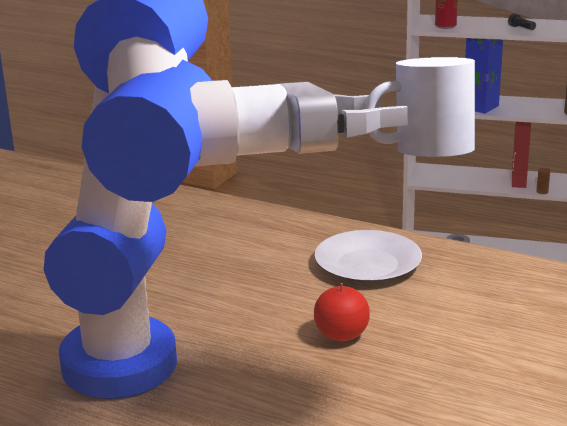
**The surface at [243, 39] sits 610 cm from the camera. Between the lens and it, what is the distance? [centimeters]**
610 cm from the camera.

